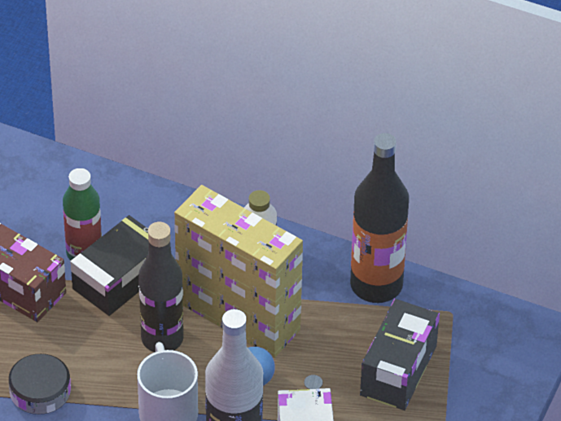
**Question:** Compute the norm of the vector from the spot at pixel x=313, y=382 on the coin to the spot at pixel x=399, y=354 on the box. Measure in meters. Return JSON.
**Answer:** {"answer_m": 0.14}

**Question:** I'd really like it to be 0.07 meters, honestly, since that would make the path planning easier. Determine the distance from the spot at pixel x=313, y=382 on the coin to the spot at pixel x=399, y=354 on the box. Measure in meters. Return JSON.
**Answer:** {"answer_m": 0.14}

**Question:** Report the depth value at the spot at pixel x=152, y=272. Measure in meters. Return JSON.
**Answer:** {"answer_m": 3.89}

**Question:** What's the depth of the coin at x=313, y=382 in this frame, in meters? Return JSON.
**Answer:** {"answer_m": 3.98}

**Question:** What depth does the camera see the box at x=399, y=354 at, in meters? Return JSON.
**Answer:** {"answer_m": 3.92}

